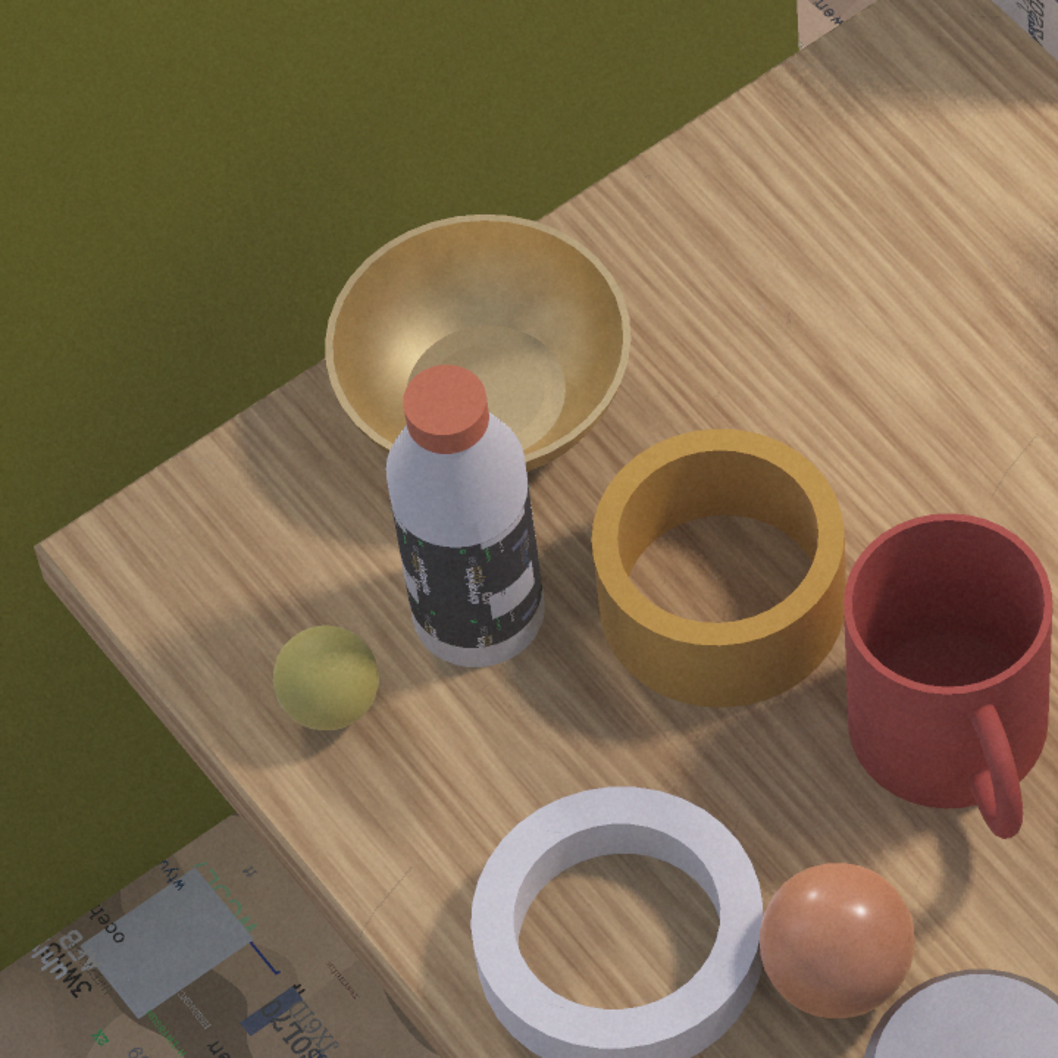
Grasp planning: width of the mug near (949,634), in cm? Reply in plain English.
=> It's about 7 centimeters across.
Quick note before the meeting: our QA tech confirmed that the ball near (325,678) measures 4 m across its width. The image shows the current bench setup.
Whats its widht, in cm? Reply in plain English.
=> About 4 centimeters, going by the photo. Is 4 m a typo?
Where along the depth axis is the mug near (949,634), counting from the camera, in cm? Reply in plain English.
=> That's 191 centimeters.
